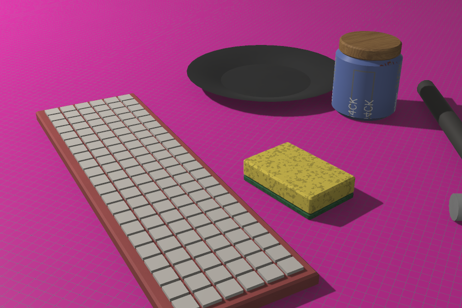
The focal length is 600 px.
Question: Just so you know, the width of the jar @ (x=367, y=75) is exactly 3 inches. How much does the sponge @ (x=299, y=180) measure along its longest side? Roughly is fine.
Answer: 4 inches.

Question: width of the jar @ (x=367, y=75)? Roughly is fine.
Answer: 3 inches.

